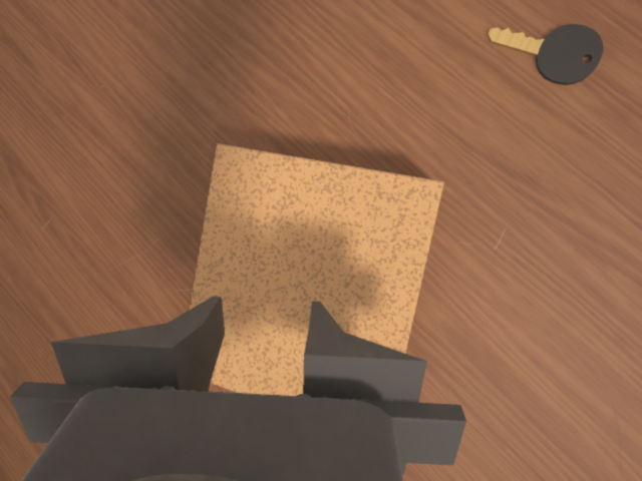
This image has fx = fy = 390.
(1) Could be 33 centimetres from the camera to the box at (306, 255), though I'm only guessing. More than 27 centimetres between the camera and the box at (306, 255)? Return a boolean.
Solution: false
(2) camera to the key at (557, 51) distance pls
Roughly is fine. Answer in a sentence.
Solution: The range from the camera to the key at (557, 51) is 19 centimetres.
